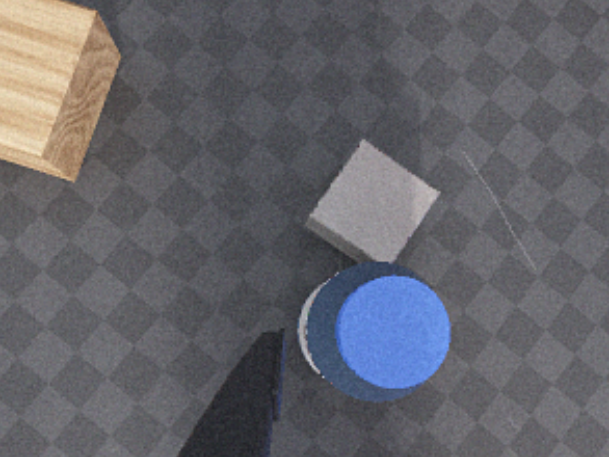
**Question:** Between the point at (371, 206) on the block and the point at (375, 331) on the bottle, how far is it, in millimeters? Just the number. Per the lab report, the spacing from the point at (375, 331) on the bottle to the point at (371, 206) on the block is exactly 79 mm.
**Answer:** 79

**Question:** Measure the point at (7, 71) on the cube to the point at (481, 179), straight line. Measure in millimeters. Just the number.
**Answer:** 160

